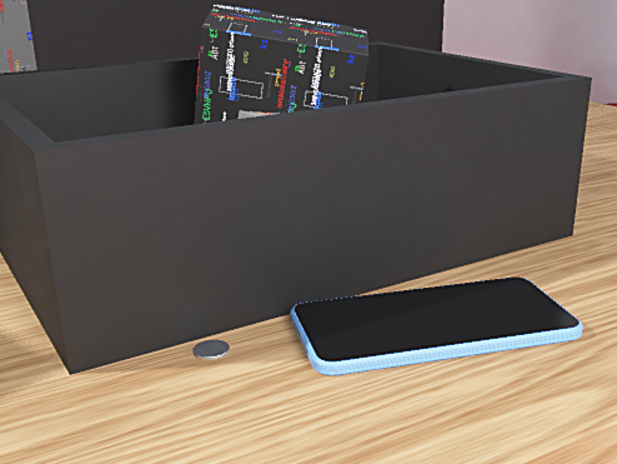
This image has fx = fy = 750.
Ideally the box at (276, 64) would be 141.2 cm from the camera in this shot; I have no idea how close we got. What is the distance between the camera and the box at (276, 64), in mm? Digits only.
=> 550
